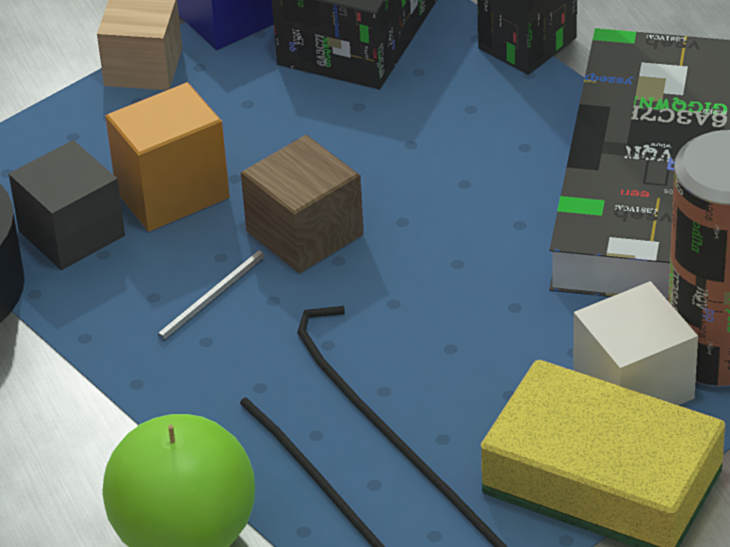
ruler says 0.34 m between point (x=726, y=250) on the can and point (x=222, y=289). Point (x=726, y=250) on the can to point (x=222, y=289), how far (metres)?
The vector from point (x=726, y=250) on the can to point (x=222, y=289) has a length of 0.34 m.

